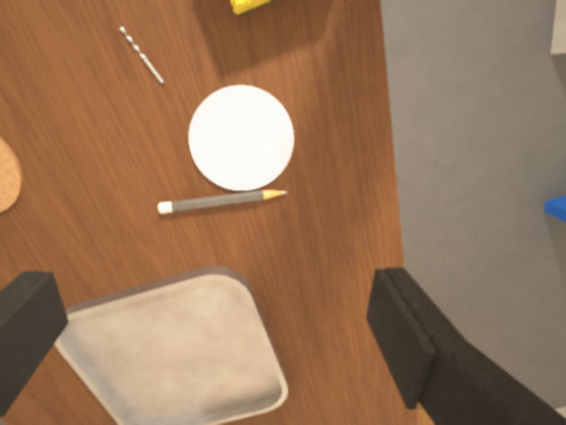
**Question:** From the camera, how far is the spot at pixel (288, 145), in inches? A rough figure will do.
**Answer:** 11

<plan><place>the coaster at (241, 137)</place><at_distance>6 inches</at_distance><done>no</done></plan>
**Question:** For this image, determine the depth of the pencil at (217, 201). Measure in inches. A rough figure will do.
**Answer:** 12

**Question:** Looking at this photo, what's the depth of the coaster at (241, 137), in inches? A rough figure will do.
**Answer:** 11

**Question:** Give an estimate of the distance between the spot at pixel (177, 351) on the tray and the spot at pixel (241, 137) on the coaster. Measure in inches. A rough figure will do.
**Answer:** 11

